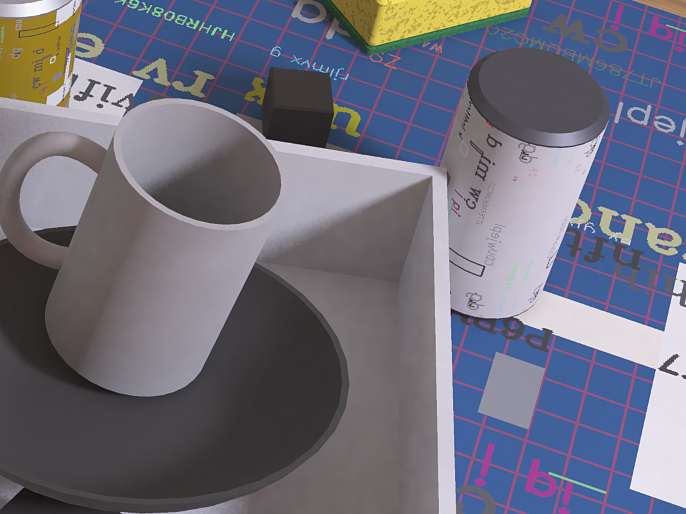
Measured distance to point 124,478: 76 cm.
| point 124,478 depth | 76 cm. |
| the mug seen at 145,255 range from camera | 74 cm. |
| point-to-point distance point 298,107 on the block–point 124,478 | 26.1 cm. |
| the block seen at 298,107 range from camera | 95.6 cm. |
